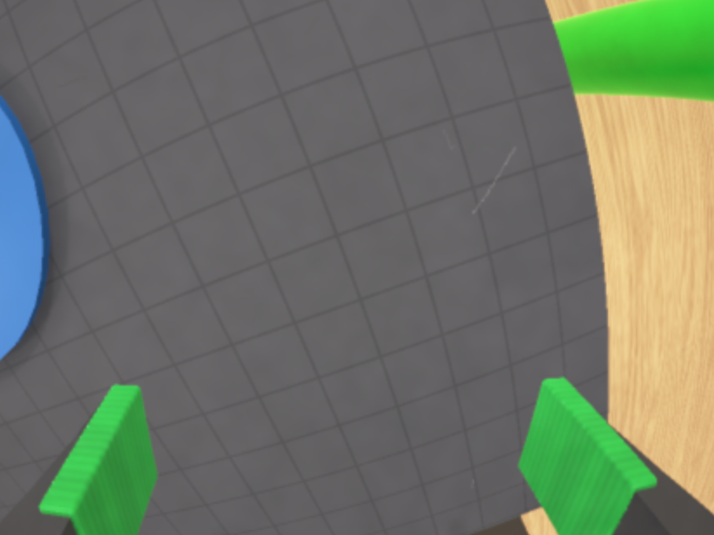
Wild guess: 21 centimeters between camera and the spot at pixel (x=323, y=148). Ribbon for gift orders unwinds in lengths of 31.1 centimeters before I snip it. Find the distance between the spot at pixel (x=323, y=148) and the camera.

Around 10.2 centimeters.

